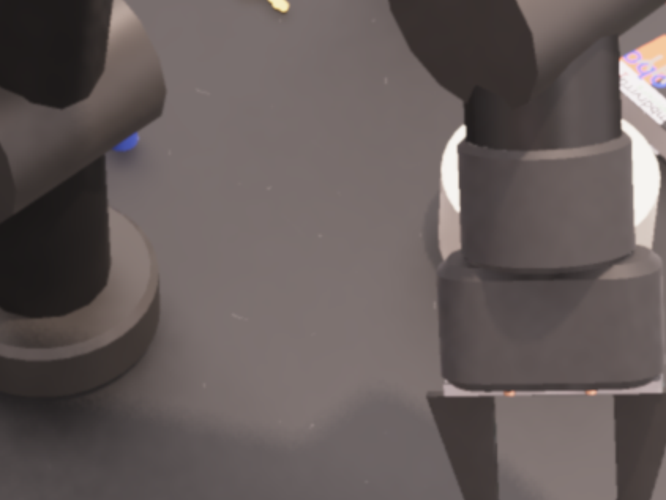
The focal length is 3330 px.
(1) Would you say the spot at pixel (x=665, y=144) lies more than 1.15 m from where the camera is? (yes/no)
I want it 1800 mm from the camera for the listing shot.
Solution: yes
